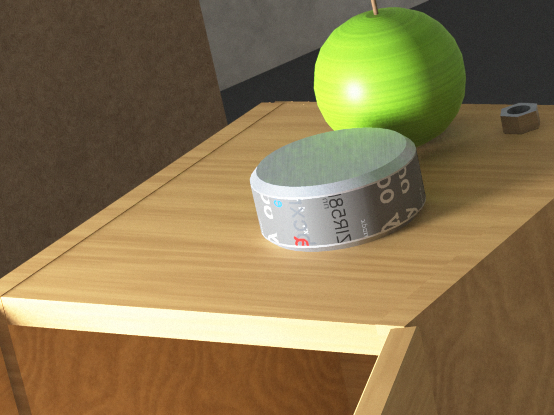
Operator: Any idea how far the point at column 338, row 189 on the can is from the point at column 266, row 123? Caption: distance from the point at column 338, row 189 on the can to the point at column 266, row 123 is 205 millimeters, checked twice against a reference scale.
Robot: 205 millimeters
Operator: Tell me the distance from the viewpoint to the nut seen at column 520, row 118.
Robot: 1220 millimeters from the camera.
